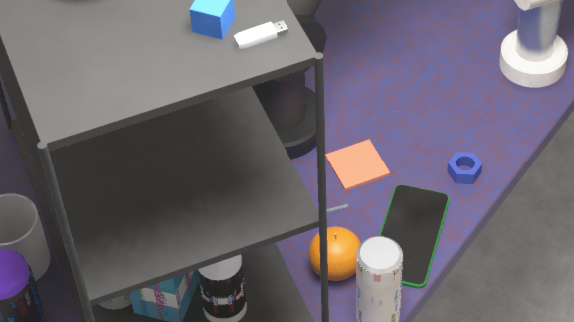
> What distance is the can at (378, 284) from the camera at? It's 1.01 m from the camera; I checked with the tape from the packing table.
1.01 m
